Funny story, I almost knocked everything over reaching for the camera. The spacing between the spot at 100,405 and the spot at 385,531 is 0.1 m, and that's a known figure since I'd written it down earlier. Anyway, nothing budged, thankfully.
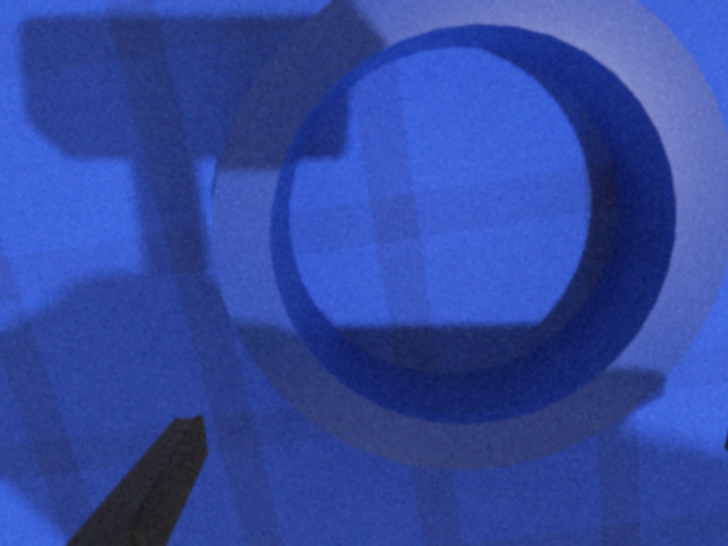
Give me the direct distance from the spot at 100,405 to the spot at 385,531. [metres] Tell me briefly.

I'll go with the given 0.1 m.

